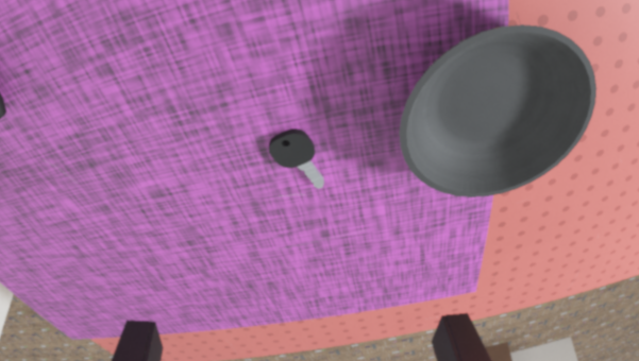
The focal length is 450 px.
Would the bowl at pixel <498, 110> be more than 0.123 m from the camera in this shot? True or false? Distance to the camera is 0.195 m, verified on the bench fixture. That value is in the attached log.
true

